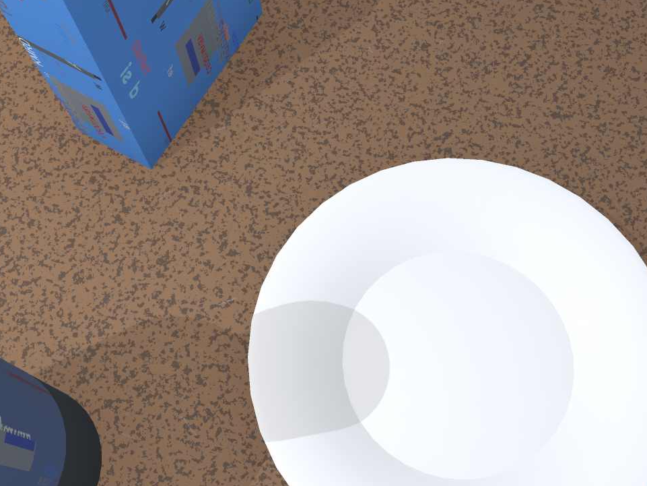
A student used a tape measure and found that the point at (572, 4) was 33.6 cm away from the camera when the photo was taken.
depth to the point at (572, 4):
33.6 cm
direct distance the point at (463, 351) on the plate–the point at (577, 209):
6.5 cm
